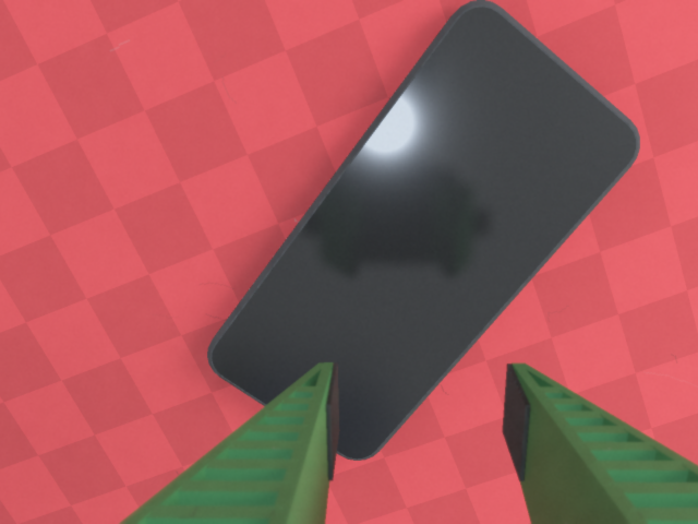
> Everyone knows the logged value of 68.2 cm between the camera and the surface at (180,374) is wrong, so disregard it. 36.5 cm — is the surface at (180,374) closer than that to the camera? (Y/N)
Y.
